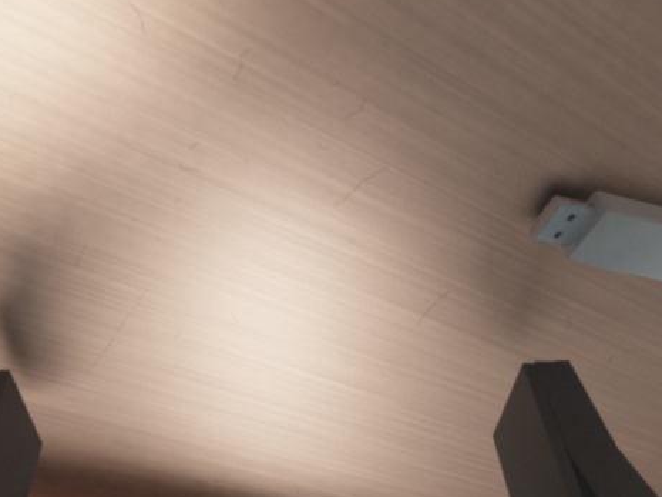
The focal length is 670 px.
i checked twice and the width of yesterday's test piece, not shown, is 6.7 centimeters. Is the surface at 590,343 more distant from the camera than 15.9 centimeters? No
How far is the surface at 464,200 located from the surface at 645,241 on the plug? 3 centimeters
